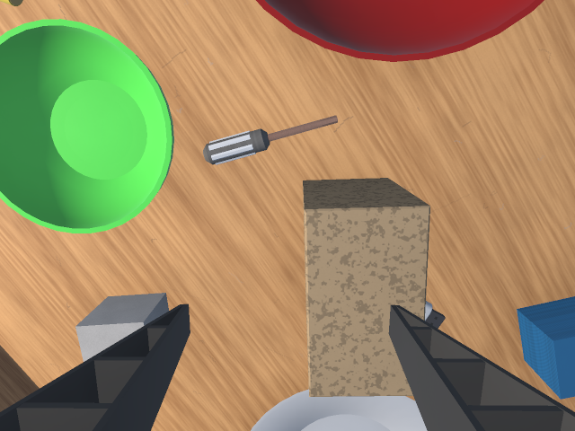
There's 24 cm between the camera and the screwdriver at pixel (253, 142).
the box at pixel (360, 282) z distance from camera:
18 cm
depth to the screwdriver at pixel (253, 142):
24 cm
